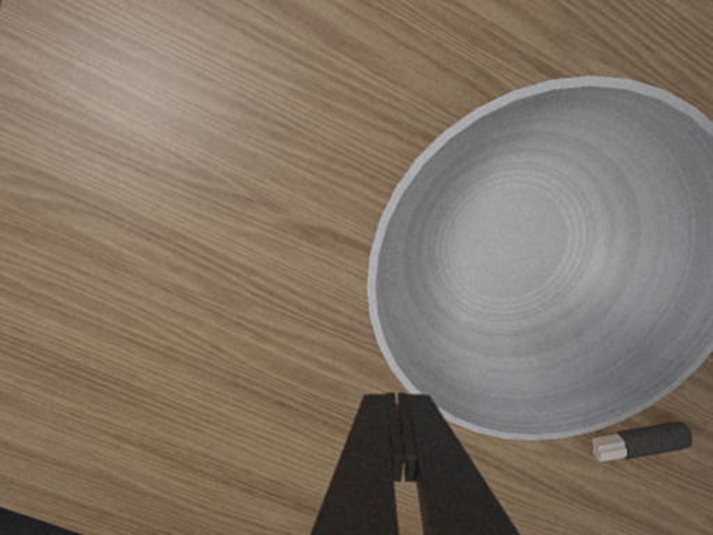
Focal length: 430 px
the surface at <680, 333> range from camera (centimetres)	18.3
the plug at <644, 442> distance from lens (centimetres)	24.5
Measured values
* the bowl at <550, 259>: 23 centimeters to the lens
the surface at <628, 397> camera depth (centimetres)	19.7
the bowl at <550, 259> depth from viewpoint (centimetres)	23
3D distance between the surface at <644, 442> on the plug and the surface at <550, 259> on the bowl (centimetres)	13.4
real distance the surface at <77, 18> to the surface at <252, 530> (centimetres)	31.8
